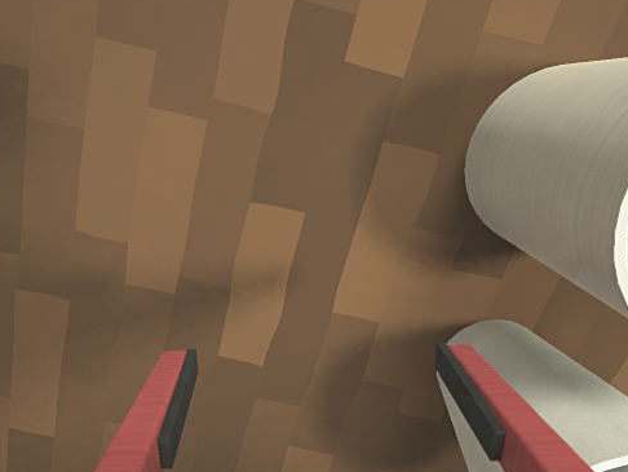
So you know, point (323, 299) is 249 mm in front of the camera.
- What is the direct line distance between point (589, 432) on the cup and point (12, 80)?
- ~278 mm
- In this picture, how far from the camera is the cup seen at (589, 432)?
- ~161 mm
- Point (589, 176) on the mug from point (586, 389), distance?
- ~92 mm
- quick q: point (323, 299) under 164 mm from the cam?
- no
